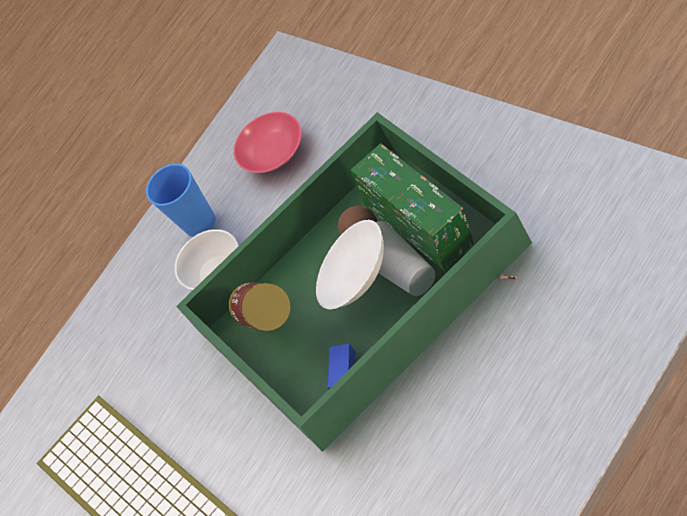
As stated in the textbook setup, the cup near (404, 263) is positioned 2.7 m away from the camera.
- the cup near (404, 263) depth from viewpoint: 2.7 m
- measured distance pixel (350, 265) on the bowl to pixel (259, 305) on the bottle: 0.21 m
